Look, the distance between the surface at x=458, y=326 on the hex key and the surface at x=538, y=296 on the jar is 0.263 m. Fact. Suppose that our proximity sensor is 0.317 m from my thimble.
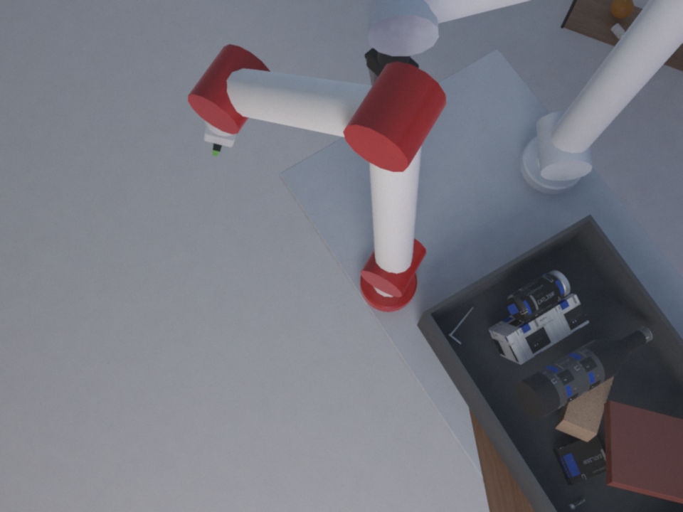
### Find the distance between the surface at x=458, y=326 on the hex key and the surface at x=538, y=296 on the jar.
Straight-line distance, the surface at x=458, y=326 on the hex key to the surface at x=538, y=296 on the jar: 0.263 m.

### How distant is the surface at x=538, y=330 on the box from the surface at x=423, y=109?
As the crow flies, the surface at x=538, y=330 on the box to the surface at x=423, y=109 is 0.972 m.

